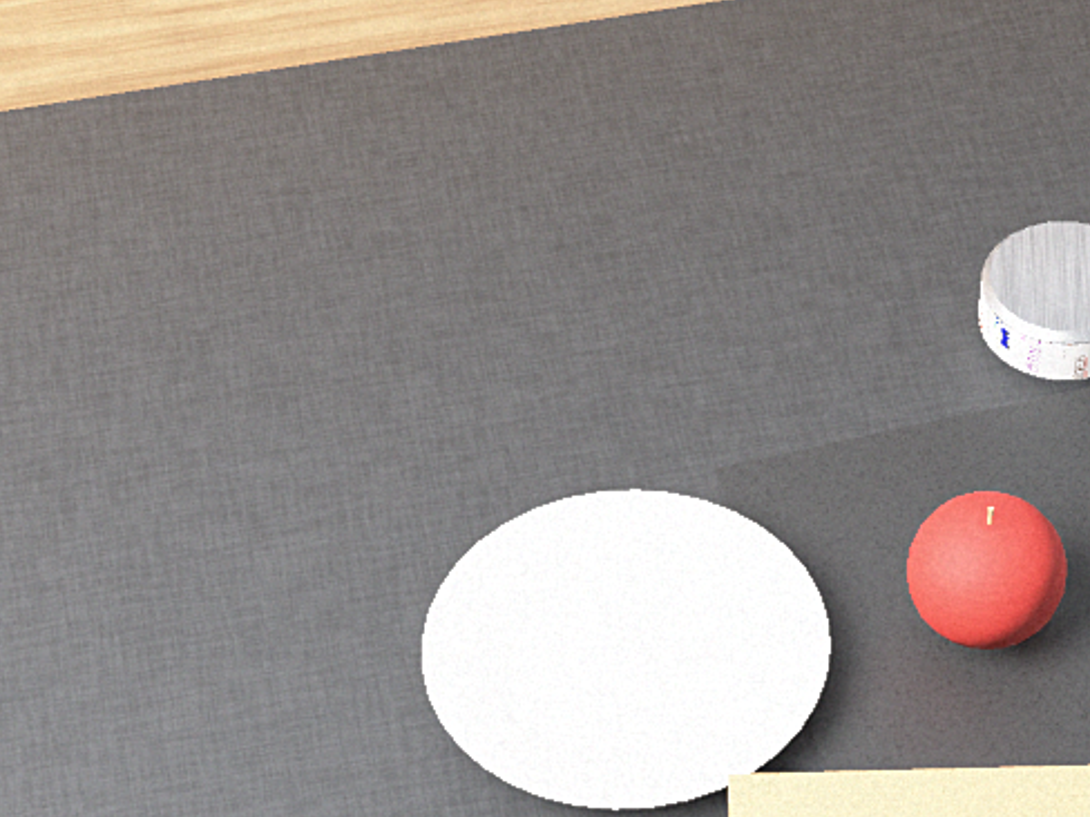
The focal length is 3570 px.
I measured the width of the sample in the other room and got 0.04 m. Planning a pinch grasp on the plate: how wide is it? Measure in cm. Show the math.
Distance ≈ 166.8 cm
Endpoints: (423, 649), (827, 649)
Apparent size = 827 − 423 = 404 px
Actual size = distance × apparent size / focal length = 166.8 × 404 / 3570 = 18.9 cm
